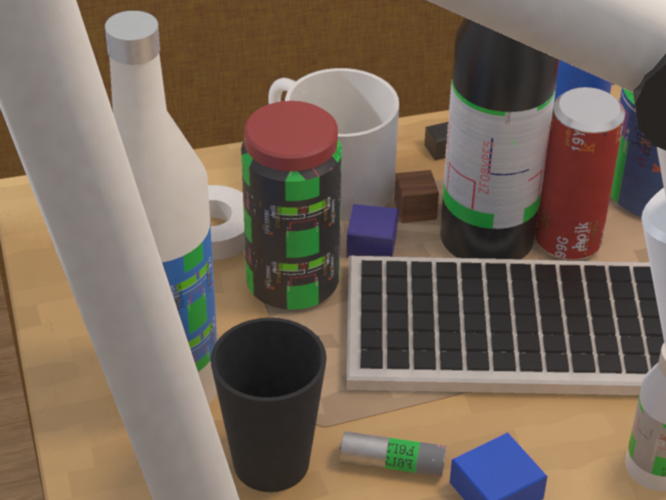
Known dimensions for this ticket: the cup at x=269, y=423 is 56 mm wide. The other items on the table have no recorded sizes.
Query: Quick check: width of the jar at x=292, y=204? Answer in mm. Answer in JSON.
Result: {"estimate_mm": 60}
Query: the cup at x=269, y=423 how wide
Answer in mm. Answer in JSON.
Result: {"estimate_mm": 56}
